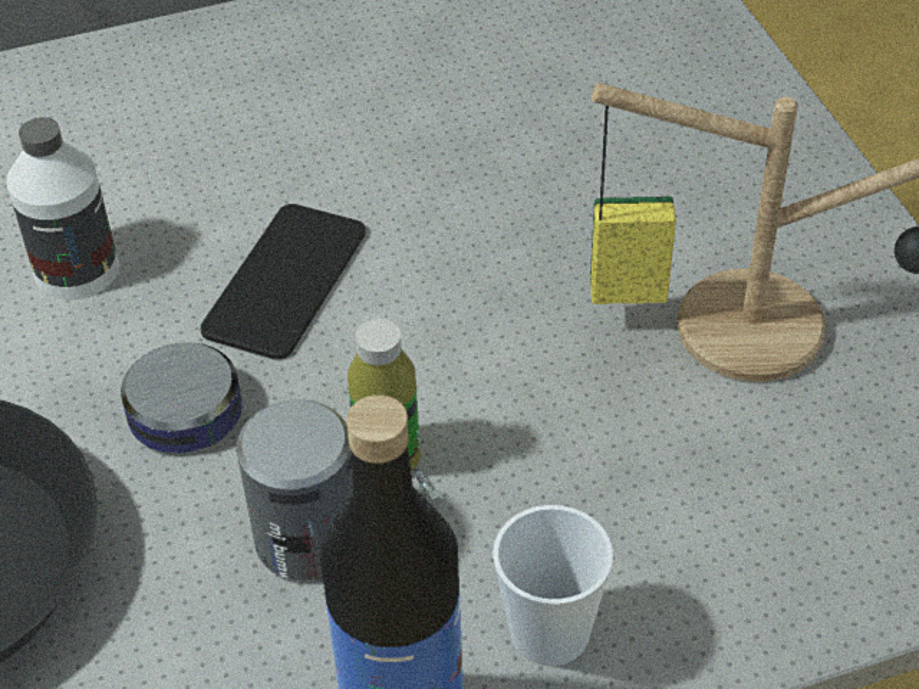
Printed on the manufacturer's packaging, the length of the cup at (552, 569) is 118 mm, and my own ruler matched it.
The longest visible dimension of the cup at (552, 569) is 118 mm.
